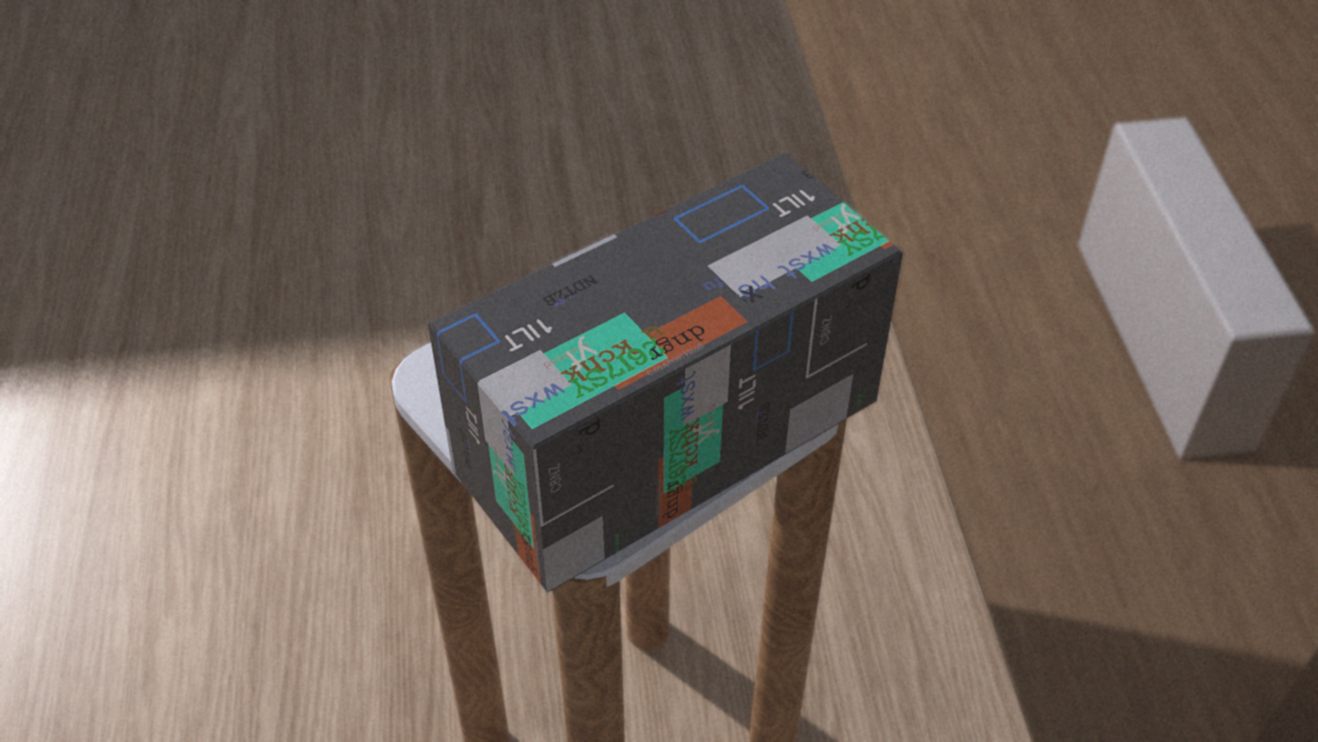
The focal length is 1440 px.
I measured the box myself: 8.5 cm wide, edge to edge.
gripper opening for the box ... 8.5 cm
